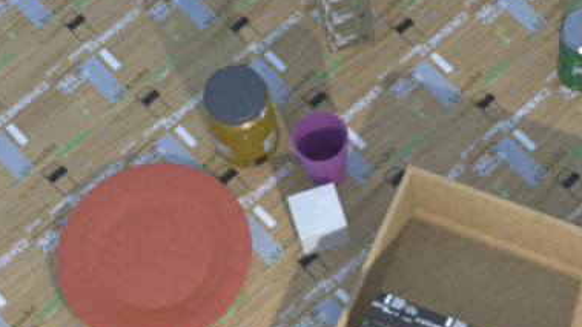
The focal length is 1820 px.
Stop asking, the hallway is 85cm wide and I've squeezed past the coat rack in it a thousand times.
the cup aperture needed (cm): 7
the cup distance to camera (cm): 232
